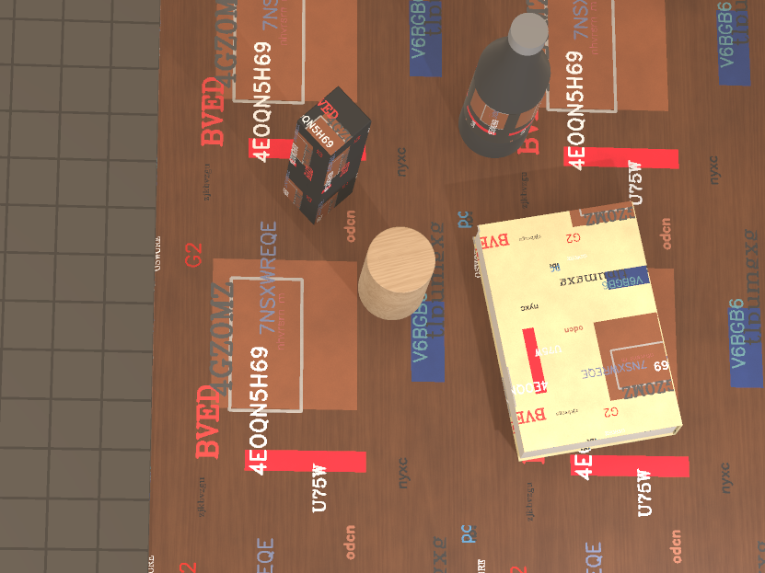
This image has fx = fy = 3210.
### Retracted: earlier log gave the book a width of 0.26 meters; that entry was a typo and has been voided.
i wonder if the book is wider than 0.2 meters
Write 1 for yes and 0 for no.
0

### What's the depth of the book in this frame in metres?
Approximately 2.65 meters.

